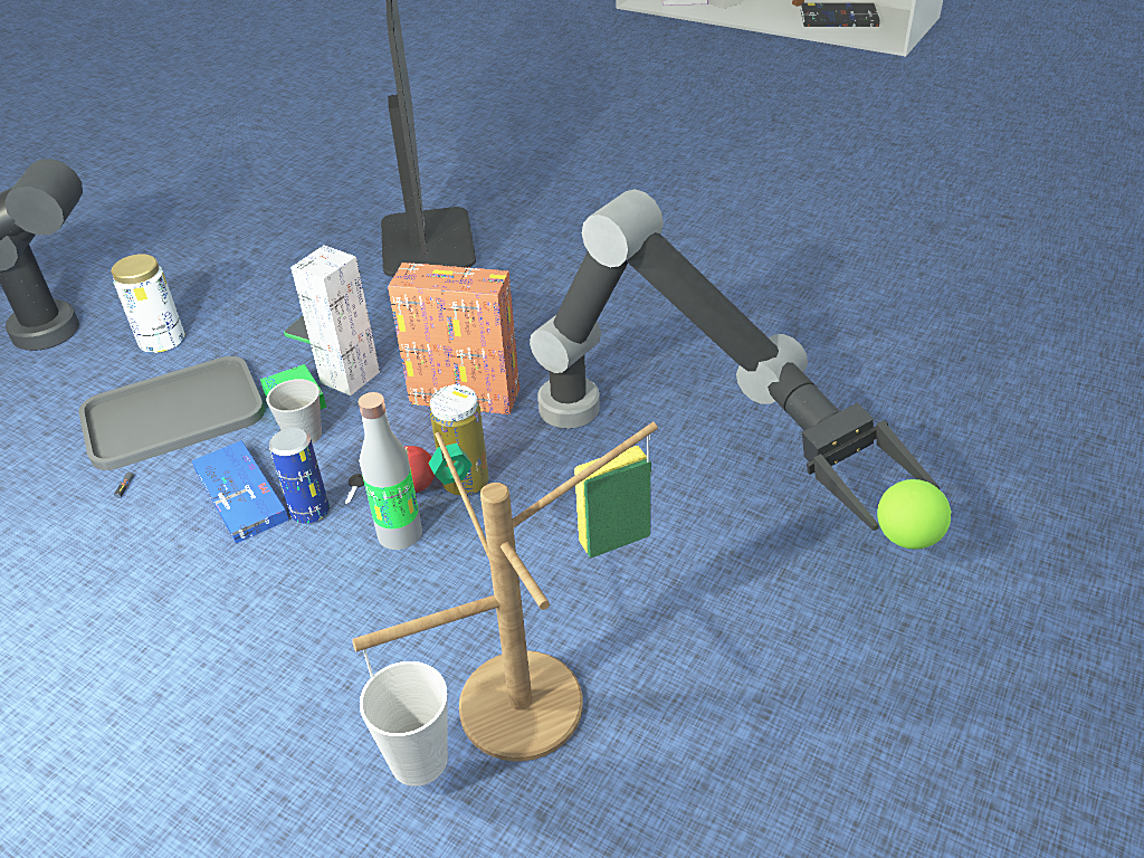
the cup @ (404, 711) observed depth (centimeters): 105.2
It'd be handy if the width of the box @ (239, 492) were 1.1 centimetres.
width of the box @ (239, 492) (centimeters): 7.4
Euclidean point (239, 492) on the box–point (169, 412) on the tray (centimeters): 25.8
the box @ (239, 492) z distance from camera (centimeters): 140.3
